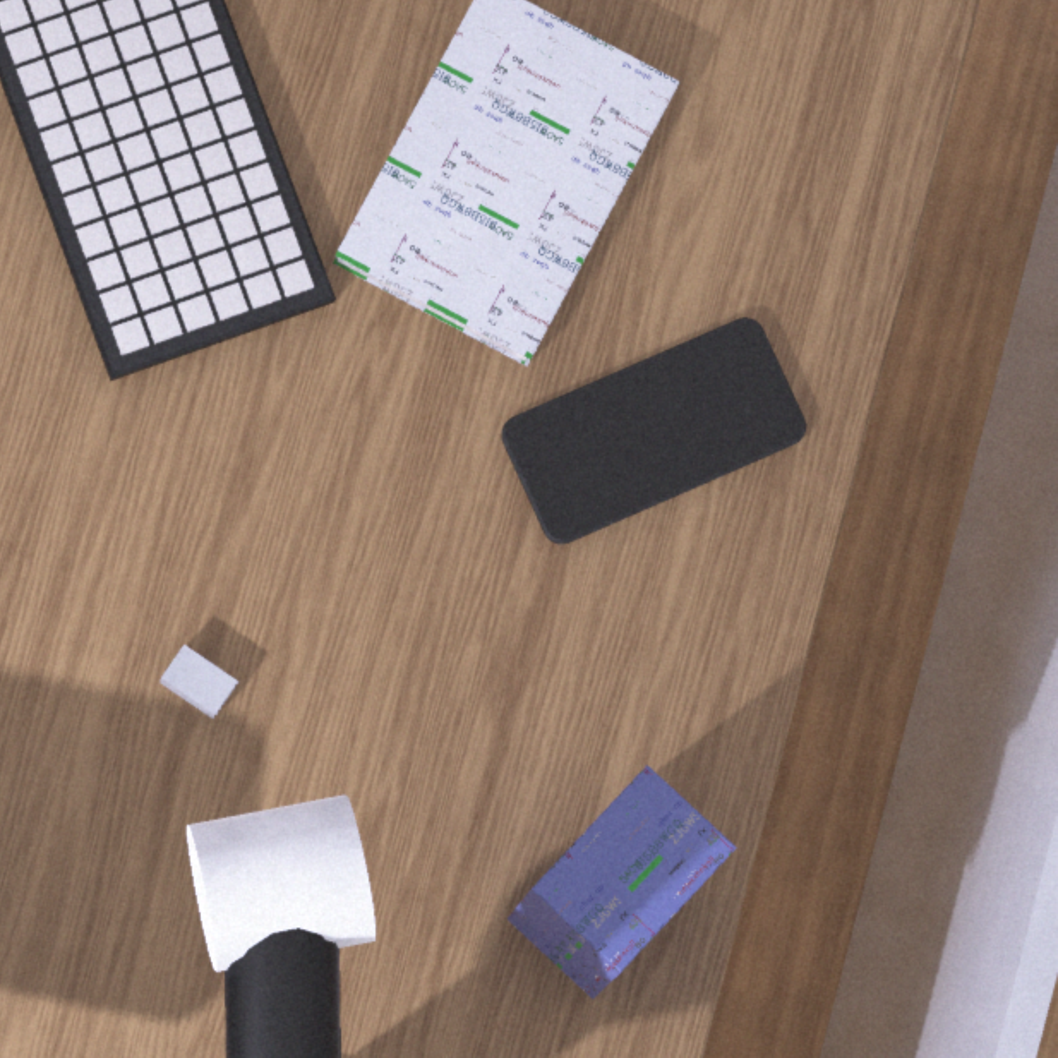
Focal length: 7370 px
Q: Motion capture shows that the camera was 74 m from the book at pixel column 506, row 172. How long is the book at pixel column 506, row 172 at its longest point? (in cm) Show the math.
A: 74 m can't be right, so I'll go by the picture.
Depth ~ 400.3 cm
Edge pixels: (429, 314), (581, 30)
Span in the image = sqrt((581 - 429)**2 + (314 - 30)**2) = 322 px
Actual span = depth * span in the image / focal length = 400.3 * 322 / 7370 = 17.5 cm
